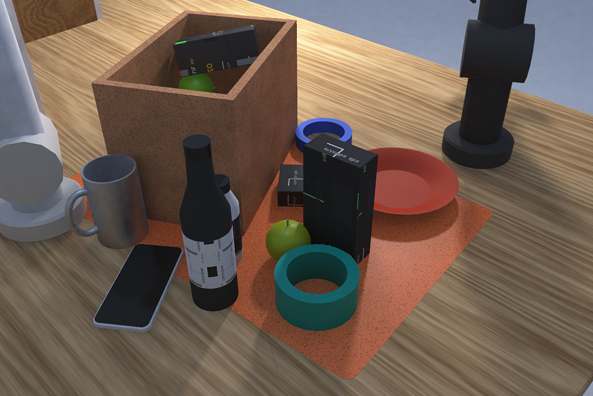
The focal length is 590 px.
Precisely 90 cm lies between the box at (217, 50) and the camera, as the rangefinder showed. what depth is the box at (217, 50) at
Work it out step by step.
Distance: about 90.0 cm (from the question)
There's nothing to calculate: the depth is 90.0 cm.
